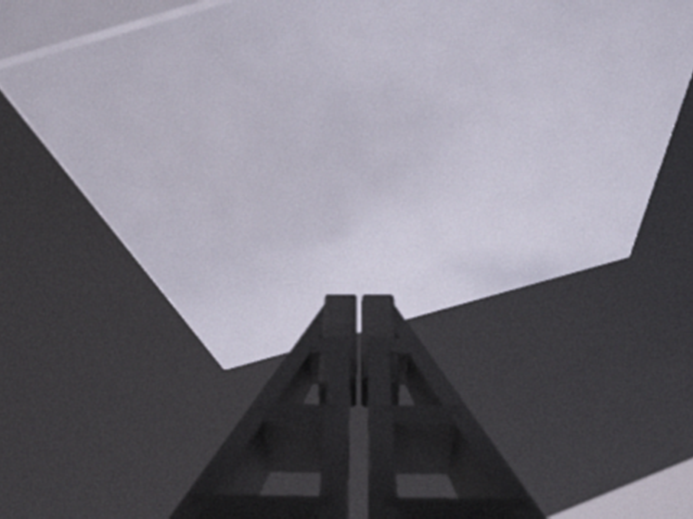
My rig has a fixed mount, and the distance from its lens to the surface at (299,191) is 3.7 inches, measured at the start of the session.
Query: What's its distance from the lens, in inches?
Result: 3.7 inches
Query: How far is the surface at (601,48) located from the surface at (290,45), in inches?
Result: 1.7 inches
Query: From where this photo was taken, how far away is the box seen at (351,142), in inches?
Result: 3.5 inches
